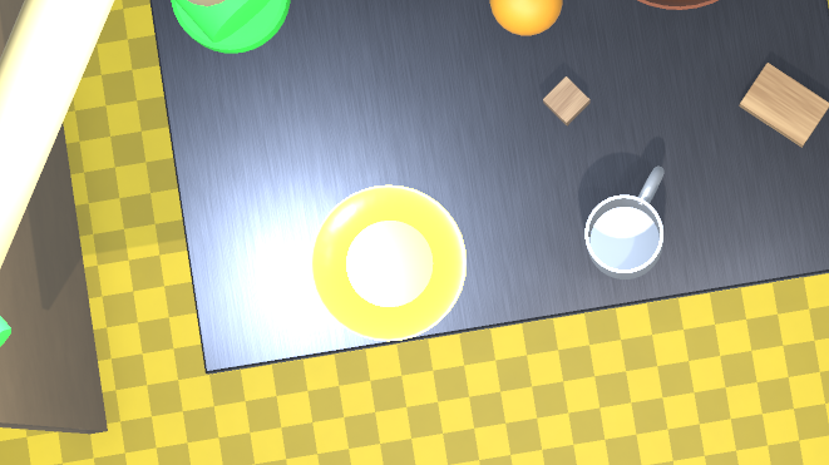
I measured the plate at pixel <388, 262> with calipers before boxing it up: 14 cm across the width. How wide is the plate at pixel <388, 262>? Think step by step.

True span ≈ 14.0 cm (your figure)
So the width is 14.0 cm.
